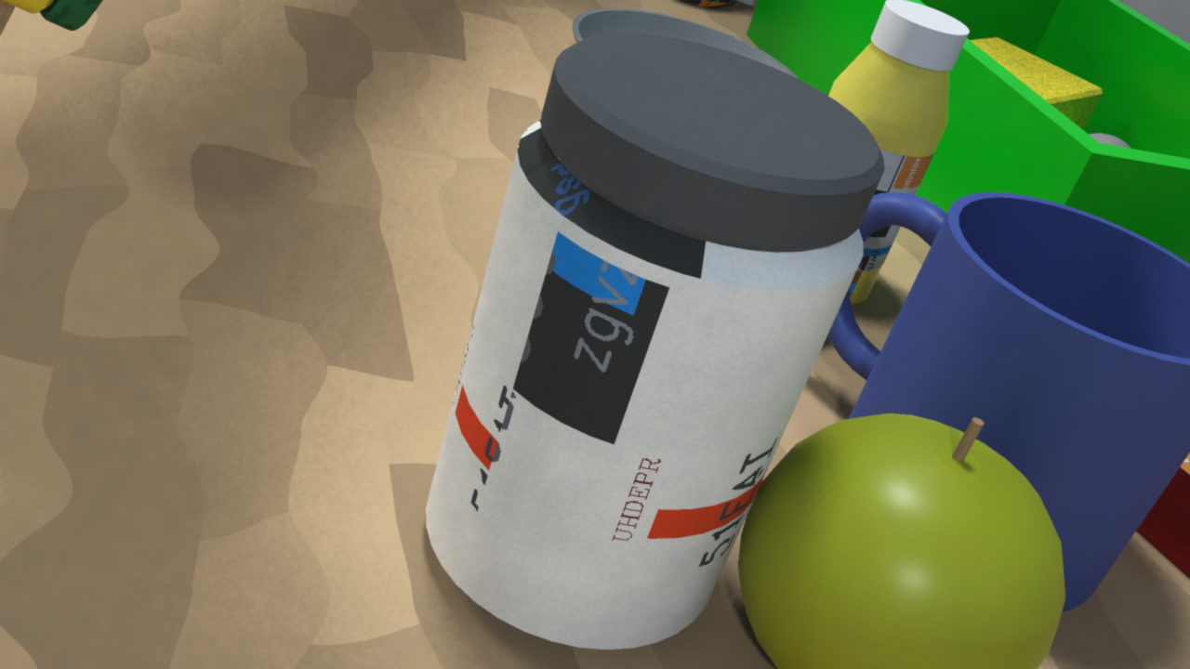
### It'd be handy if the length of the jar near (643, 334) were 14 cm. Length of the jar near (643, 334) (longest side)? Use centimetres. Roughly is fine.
It's 13 cm long.

